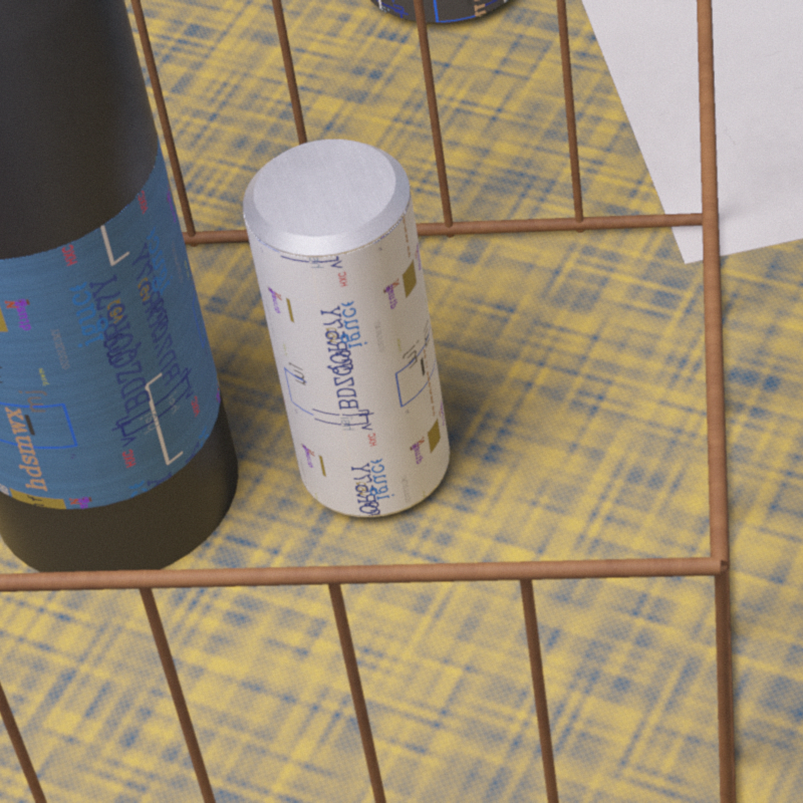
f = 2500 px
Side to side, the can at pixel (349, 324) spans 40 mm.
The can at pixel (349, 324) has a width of 40 mm.
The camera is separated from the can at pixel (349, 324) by 617 mm.
